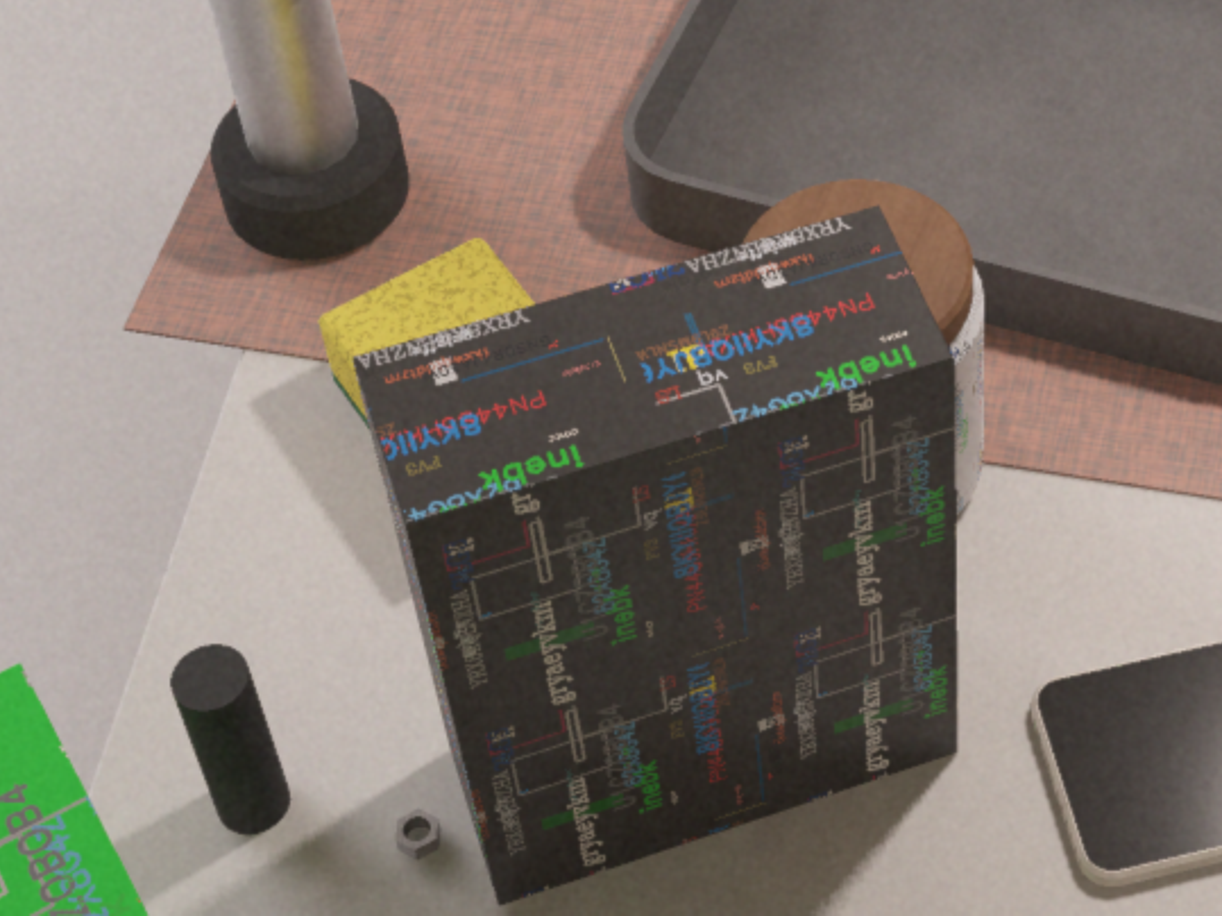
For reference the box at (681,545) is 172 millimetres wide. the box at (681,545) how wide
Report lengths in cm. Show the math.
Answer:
True size ≈ 17.2 cm (given)
Answer: 17.2 cm
